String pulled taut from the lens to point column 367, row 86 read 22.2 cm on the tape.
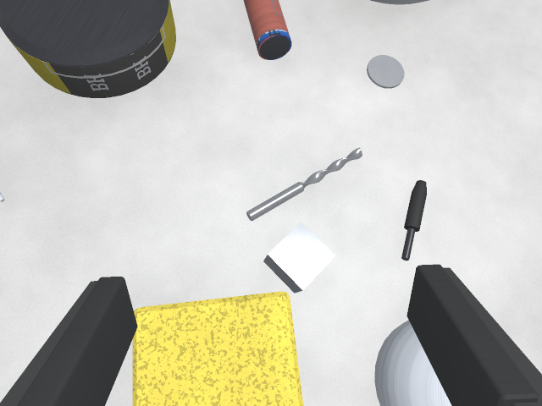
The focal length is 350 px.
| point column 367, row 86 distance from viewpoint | 22.2 cm. |
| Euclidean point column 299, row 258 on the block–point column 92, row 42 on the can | 14.3 cm. |
